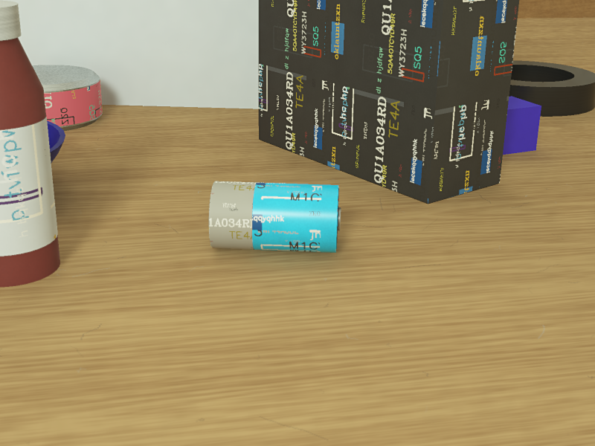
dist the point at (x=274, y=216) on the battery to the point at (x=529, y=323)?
4.9 inches
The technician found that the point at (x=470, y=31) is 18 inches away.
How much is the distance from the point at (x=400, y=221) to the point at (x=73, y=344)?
7.8 inches
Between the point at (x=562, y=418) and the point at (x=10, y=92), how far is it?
9.7 inches
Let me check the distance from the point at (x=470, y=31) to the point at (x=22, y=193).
9.9 inches
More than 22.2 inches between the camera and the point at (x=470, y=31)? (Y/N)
N
